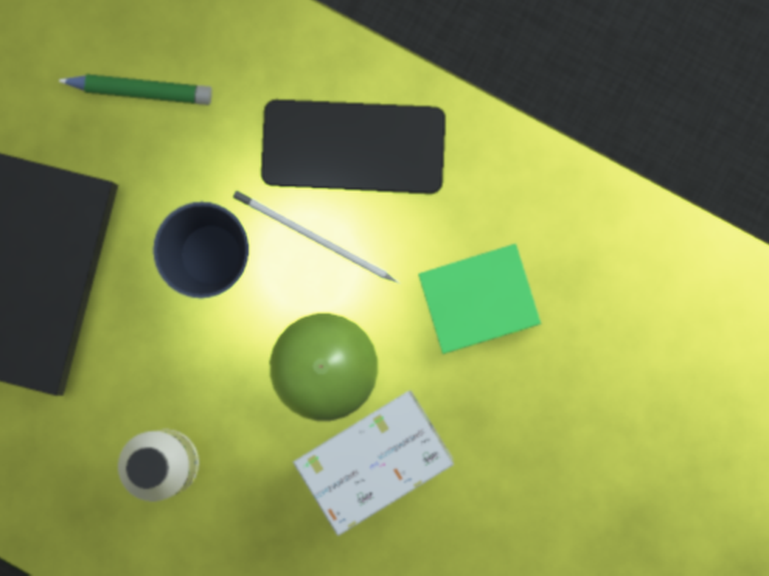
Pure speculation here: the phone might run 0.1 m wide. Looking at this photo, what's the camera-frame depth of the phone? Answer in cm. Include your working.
Physical size ~ 6.9 cm
Opposite edges: (351, 190), (355, 102)
Apparent size = sqrt((355 - 351)**2 + (190 - 102)**2) = 88 px
Focal length ~ 2570 px
Distance from the camera = focal length * physical size / apparent size = 2570 * 6.9 / 88 = 201.5 cm
